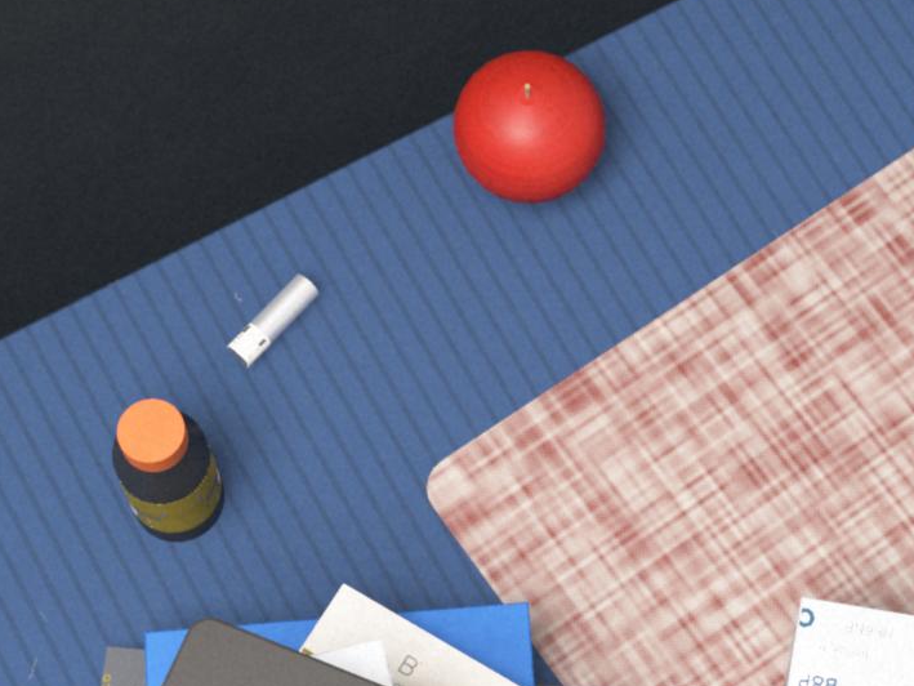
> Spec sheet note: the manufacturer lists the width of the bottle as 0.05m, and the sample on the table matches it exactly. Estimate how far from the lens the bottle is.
1.63m.
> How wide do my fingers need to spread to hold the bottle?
0.05m.
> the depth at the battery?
1.74m.
